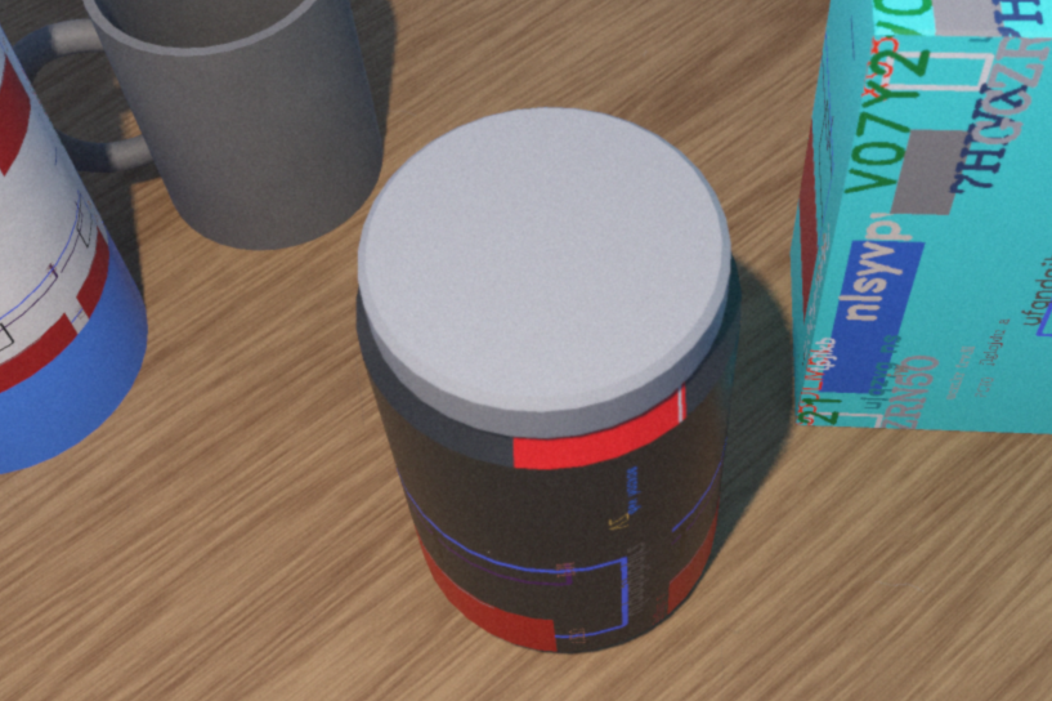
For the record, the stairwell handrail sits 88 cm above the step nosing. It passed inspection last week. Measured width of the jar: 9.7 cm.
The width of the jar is 9.7 cm.
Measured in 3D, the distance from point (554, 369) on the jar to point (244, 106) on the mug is 21 cm.
